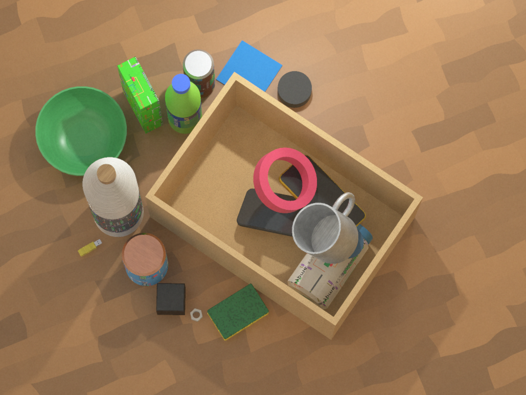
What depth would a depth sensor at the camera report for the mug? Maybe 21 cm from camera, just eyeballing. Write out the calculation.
True size ≈ 10.5 cm
Edges: (292, 232), (355, 226)
Apparent size = sqrt((355 - 292)^2 + (232 - 226)^2) = 63 px
Focal length ≈ 2030 px
Distance from the camera = focal length * true size / apparent size = 2030 * 10.5 / 63 = 338.3 cm
